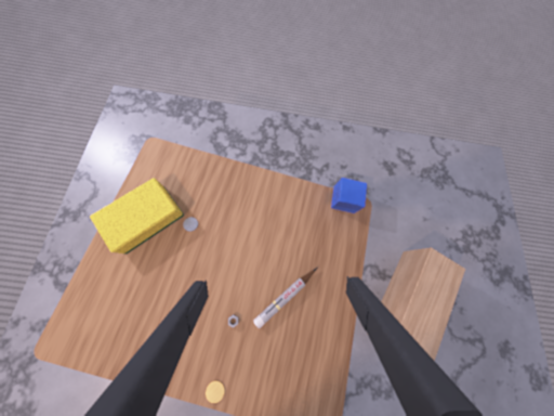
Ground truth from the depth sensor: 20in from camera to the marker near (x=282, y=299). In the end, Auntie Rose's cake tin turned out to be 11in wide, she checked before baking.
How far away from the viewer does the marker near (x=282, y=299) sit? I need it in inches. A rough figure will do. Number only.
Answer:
20
